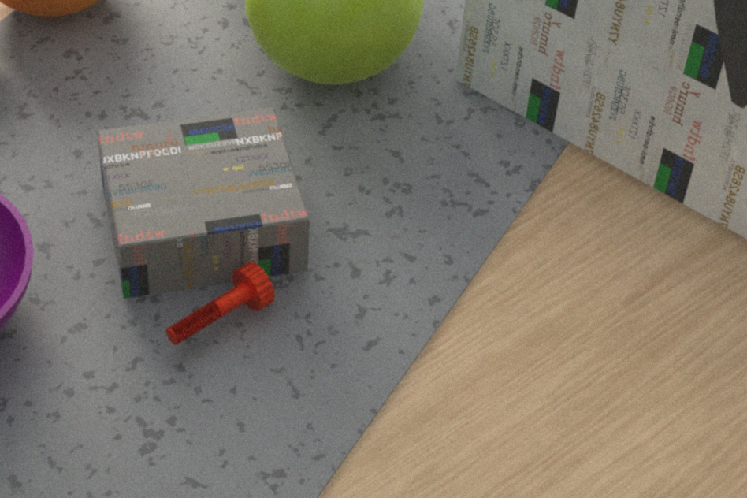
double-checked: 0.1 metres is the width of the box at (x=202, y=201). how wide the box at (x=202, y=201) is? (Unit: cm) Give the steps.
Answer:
Physical size ≈ 10.0 cm (your figure)
Answer: 10.0 cm
